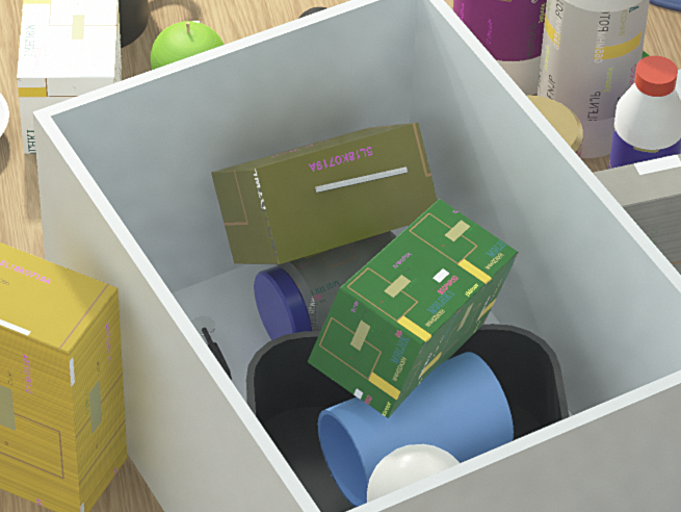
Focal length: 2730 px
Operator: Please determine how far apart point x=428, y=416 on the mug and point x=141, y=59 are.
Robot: roughly 0.52 m
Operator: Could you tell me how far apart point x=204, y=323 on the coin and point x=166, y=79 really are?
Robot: roughly 0.21 m
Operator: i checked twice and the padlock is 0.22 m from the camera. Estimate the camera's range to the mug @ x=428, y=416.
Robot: roughly 1.79 m
